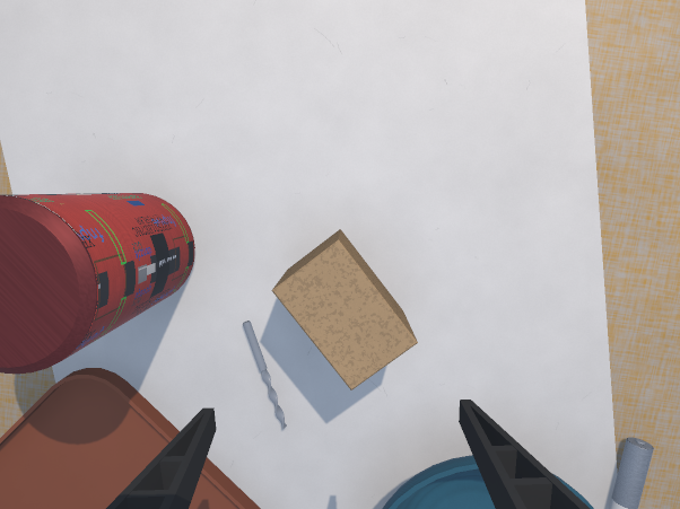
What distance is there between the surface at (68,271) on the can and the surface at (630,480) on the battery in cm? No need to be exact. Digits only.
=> 32
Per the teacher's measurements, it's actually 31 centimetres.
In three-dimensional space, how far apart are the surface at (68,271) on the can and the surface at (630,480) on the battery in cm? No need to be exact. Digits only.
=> 31
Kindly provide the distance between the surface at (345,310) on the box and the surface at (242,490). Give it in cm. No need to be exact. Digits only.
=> 16
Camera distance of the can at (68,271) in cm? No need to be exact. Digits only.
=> 16
